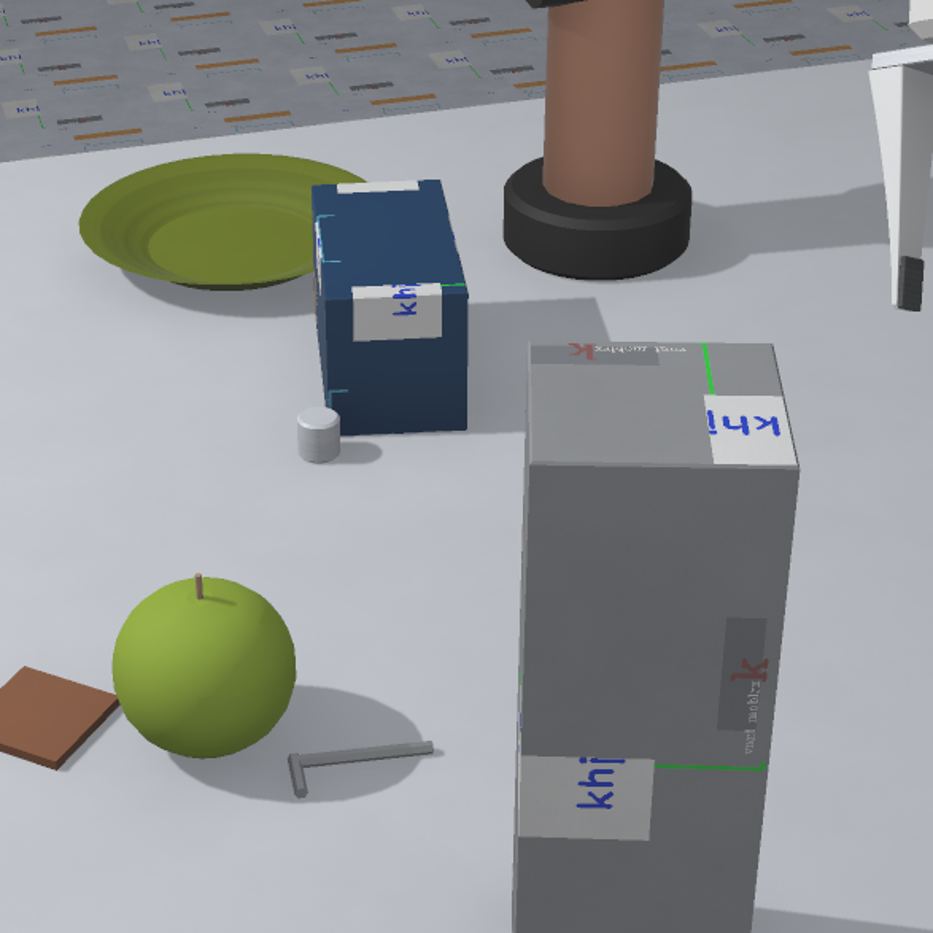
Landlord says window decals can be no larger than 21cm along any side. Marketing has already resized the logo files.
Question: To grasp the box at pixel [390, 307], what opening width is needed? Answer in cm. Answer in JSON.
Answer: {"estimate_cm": 7.2}

